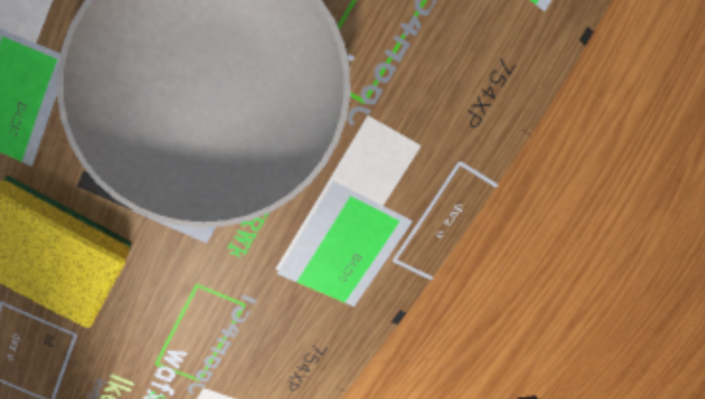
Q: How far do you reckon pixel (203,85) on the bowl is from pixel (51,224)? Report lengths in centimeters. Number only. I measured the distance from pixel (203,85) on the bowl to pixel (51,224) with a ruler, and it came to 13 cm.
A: 13
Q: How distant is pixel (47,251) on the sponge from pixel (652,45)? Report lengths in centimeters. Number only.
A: 45.2
